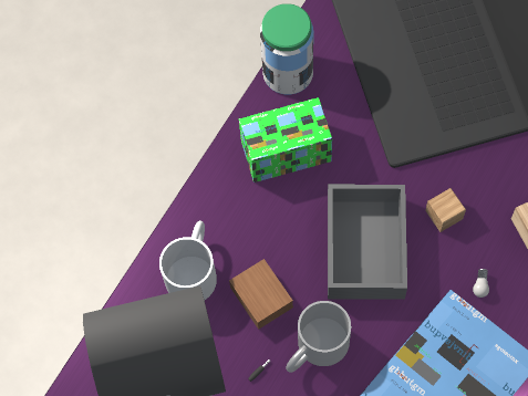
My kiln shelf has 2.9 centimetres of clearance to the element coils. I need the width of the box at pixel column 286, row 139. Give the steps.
Distance from the camera ≈ 182.4 cm
Opposite edges: (245, 151), (328, 128)
Span in the image = sqrt((328 - 245)^2 + (151 - 128)^2) = 86 px
Focal length ≈ 1300 px
Physical span = distance from the camera * span in the image / focal length = 182.4 * 86 / 1300 = 12.1 cm
